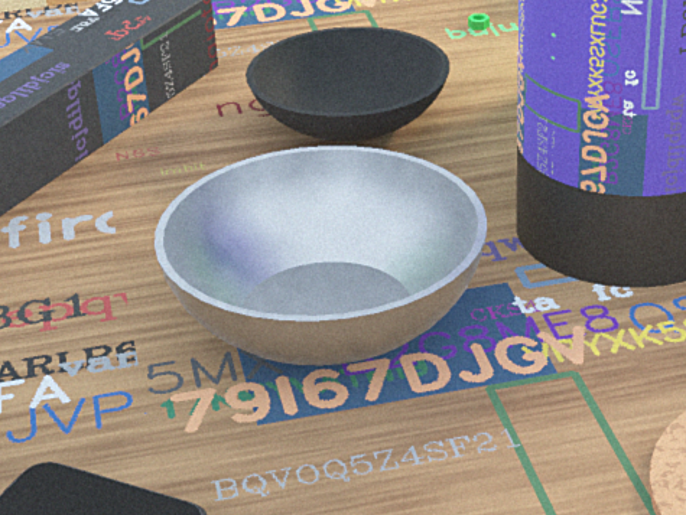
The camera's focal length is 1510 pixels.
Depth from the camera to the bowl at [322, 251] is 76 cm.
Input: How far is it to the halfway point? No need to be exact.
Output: 38 cm
